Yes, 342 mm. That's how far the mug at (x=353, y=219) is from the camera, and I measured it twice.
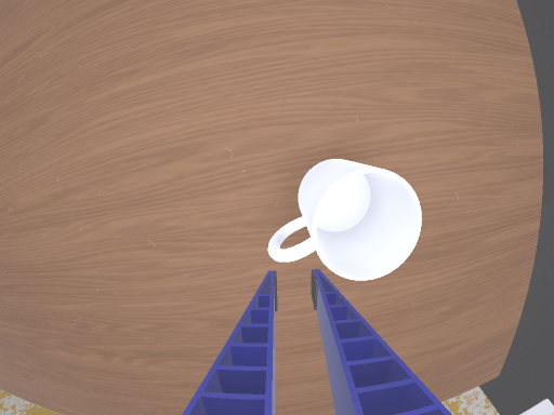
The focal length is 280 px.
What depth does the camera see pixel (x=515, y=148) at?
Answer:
approximately 325 mm
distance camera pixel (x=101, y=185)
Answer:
approximately 332 mm
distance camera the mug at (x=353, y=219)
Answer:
342 mm
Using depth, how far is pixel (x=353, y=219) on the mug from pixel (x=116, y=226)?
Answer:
approximately 322 mm
